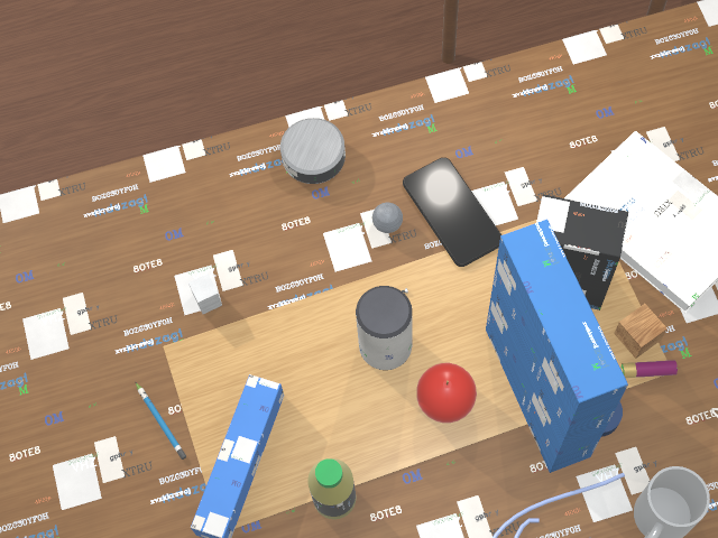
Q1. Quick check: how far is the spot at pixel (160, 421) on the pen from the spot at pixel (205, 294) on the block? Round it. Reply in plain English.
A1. The distance is about 17 cm.

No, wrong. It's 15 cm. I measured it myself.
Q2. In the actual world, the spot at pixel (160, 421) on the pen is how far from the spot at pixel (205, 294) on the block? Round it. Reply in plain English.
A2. Straight line: 15 cm.

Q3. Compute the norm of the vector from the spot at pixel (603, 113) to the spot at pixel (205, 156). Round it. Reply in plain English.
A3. 49 cm

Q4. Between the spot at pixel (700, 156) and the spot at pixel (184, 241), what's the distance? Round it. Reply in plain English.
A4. I get 62 cm.

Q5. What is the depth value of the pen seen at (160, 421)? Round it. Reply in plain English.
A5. 137 cm from the camera.

